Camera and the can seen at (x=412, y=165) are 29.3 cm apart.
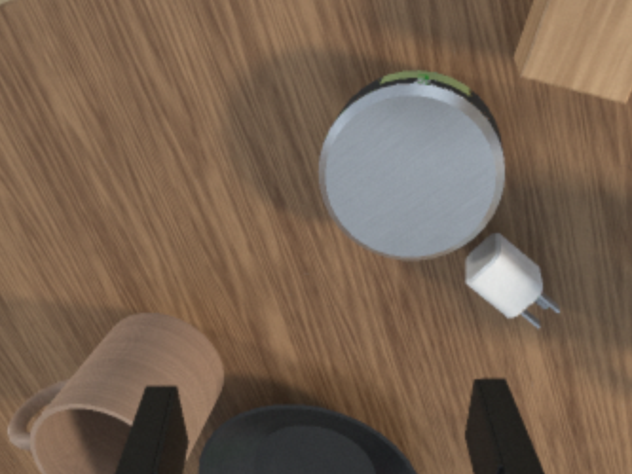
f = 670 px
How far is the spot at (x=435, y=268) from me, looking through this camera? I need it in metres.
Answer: 0.349 meters.
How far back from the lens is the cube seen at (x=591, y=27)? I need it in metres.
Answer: 0.251 meters.
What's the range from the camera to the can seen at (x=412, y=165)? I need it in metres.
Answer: 0.293 meters.
